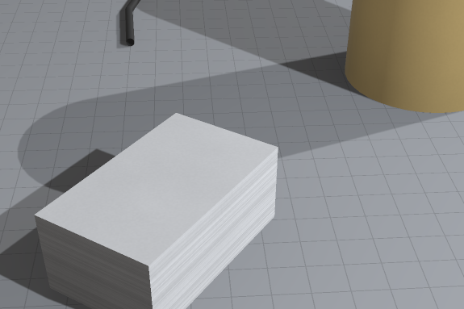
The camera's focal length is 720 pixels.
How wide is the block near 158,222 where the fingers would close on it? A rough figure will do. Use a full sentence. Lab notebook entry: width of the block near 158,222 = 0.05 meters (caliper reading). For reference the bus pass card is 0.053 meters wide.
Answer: The physical width of the block near 158,222 comes out to 0.05 meters.
